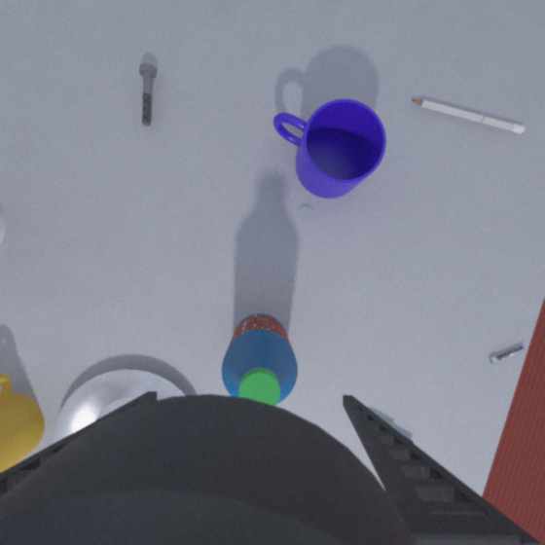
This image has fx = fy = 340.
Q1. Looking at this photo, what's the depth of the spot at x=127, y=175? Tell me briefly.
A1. The spot at x=127, y=175 sits 41.5 cm from the camera.

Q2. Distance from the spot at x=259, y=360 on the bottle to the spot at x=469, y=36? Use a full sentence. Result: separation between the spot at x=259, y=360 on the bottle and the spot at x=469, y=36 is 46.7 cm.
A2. From the spot at x=259, y=360 on the bottle to the spot at x=469, y=36 it is 46.7 cm.

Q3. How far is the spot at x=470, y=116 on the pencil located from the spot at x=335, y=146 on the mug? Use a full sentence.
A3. The segment joining the spot at x=470, y=116 on the pencil and the spot at x=335, y=146 on the mug has a length of 16.9 cm.

